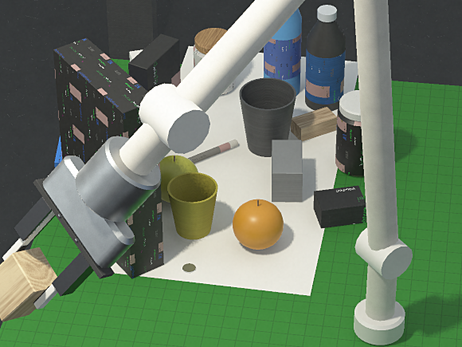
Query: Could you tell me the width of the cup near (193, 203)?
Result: 0.06 meters.
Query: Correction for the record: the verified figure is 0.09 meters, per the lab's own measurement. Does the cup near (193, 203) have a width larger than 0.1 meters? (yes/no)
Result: No.
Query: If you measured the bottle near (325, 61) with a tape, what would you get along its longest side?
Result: 0.24 meters.
